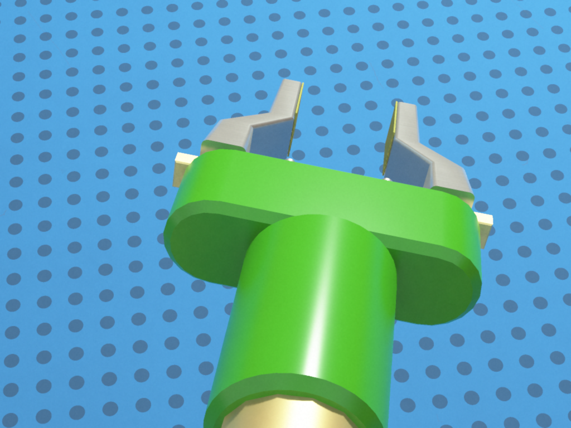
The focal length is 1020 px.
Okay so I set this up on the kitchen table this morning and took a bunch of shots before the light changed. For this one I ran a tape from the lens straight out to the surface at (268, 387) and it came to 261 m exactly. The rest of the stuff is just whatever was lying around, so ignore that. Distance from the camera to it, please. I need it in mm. It looks closer to 261 millimeters, so I'd double-check that 261 m.
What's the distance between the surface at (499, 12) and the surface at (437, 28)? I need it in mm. 57 millimeters
